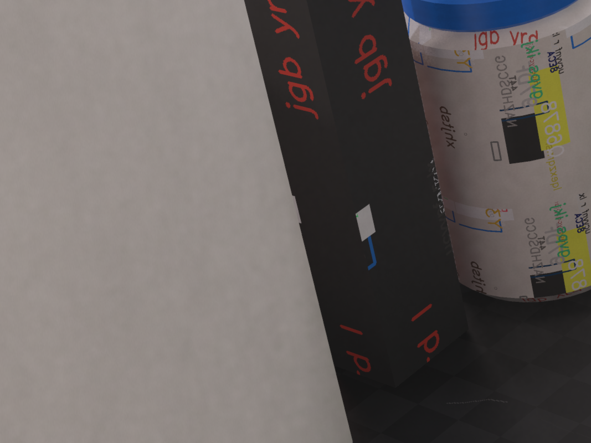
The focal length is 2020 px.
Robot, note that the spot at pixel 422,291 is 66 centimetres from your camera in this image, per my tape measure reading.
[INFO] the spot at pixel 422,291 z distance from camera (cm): 66
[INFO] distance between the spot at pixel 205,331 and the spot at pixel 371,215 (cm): 15.7
